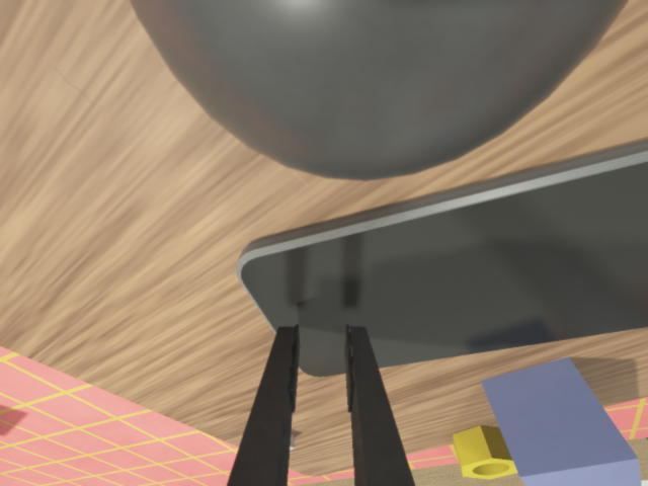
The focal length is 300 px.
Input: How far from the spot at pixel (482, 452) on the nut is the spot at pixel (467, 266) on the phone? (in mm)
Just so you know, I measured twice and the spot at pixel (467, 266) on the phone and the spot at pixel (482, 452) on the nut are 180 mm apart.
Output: 180
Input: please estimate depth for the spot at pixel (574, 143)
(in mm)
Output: 100
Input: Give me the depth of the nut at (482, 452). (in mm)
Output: 218
